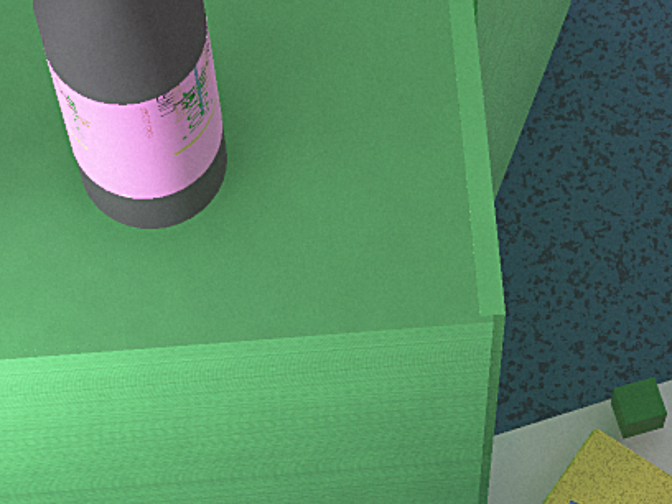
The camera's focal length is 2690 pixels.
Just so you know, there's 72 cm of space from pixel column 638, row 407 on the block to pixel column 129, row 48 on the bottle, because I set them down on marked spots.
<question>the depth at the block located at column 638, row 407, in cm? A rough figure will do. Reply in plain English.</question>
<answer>The depth is 181 cm.</answer>
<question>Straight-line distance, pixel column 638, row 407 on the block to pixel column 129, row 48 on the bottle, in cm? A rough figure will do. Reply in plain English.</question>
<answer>72 cm</answer>
